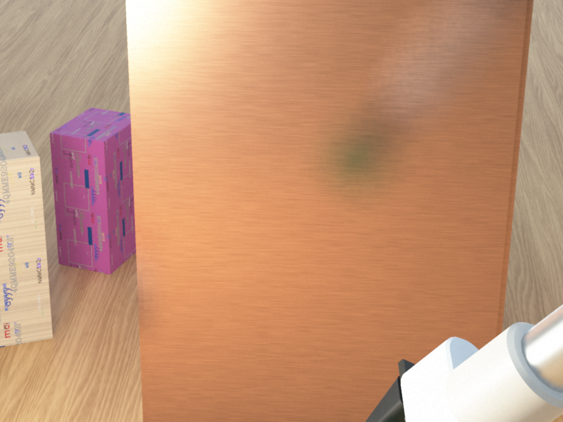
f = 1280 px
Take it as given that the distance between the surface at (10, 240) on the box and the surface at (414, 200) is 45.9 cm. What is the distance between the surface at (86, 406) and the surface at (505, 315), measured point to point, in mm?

I get 494 millimeters.

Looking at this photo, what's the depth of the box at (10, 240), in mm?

It's 1349 millimeters away.

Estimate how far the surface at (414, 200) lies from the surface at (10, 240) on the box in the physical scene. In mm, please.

From what you told me, 459 millimeters.

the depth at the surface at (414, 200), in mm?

The depth is 1134 millimeters.

